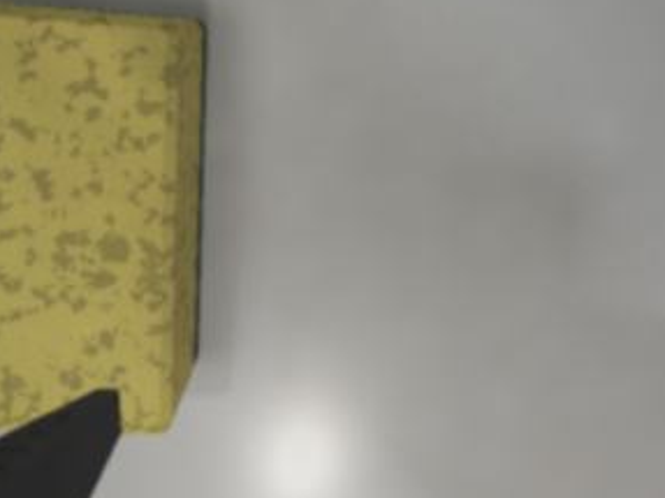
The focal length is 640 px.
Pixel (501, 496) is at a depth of 20 cm.
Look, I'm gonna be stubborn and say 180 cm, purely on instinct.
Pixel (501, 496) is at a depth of 20 cm.
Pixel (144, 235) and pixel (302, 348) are 6 cm apart.
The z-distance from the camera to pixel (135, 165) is 13 cm.
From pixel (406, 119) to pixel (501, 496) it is 12 cm.
